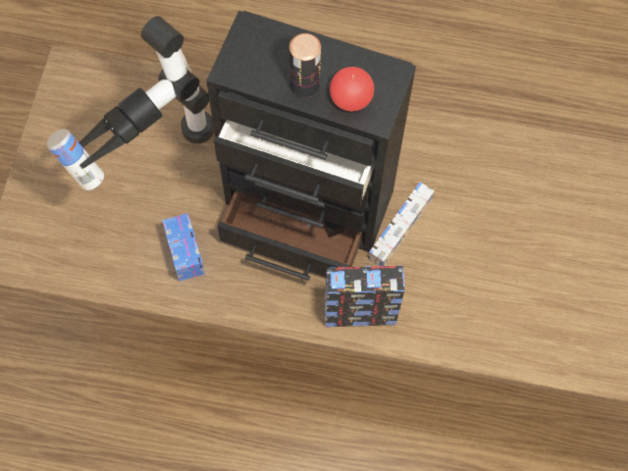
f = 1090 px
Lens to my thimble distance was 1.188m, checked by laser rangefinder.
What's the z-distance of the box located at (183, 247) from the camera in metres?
2.36 metres or so.
